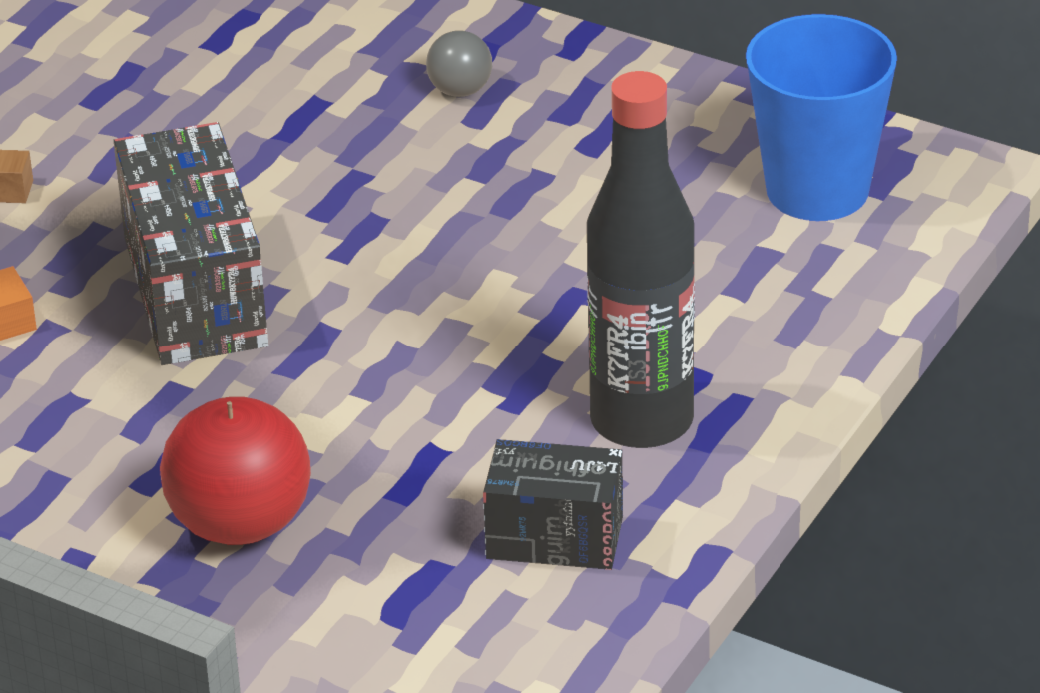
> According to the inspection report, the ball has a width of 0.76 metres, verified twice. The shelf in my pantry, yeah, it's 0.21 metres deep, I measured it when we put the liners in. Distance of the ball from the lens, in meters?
About 2.35 metres.
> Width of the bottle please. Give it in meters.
About 0.06 metres.
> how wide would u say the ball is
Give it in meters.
It looks closer to 0.04 metres, so I'd double-check that 0.76 metres.
